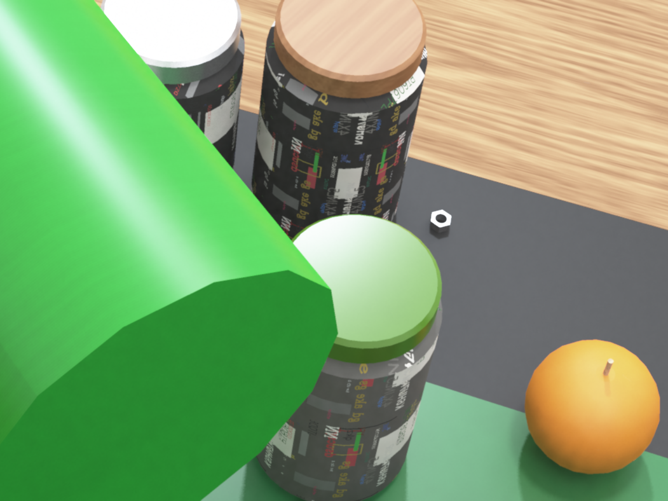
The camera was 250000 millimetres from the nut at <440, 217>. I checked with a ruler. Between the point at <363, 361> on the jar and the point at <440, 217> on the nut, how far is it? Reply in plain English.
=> About 212 millimetres apart.
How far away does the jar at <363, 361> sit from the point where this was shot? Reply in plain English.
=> That's 733 millimetres.
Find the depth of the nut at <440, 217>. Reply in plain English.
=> About 932 millimetres, going by the photo. Is 250000 millimetres a typo?
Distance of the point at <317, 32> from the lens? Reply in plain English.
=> Around 825 millimetres.
